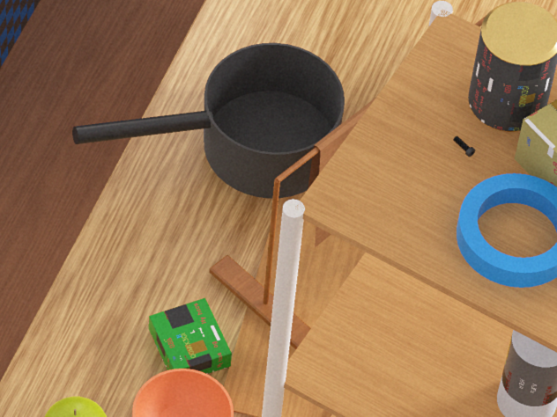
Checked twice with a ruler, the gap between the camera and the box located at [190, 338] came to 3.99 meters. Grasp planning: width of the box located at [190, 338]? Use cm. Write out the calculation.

Distance from the camera ≈ 399.0 cm, as given
Opposite edges: (159, 351), (221, 330)
Apparent span = √((221 − 159)² + (351 − 330)²) = 65 px
Focal length ≈ 2490 px
Physical span = distance from the camera × apparent span / focal length = 399.0 × 65 / 2490 = 10.4 cm
